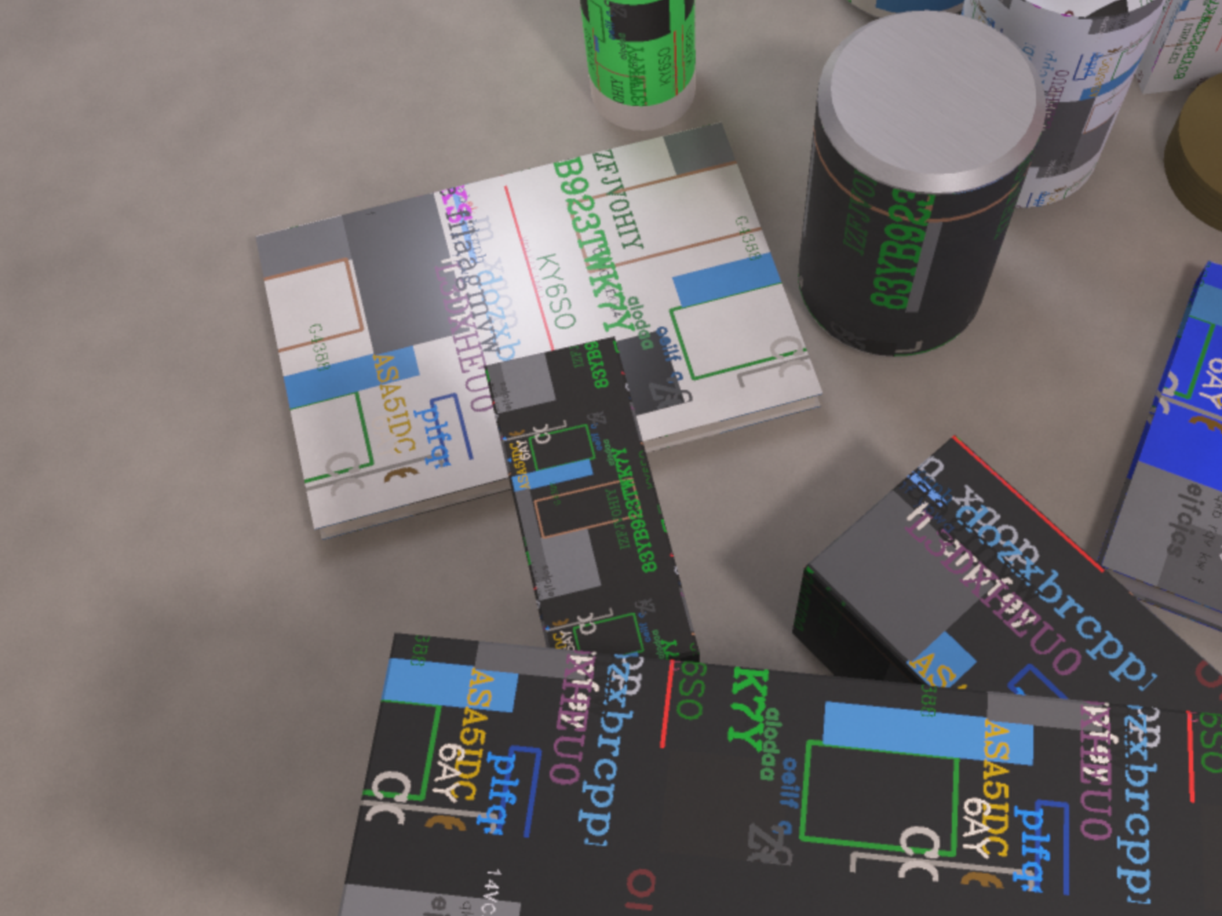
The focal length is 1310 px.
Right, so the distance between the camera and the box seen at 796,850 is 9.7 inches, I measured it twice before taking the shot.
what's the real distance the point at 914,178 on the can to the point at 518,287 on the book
~6.7 inches
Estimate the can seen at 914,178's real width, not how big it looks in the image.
~2.8 inches
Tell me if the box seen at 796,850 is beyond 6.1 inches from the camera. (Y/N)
Y
